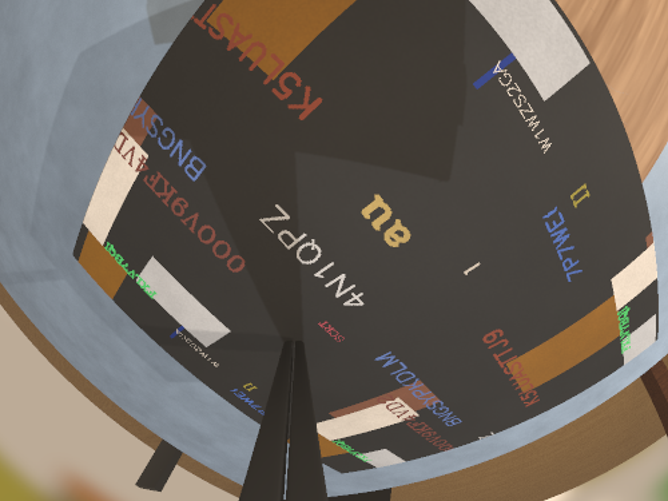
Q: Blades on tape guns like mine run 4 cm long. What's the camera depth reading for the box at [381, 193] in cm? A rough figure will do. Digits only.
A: 7
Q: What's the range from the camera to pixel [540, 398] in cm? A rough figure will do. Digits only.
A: 9
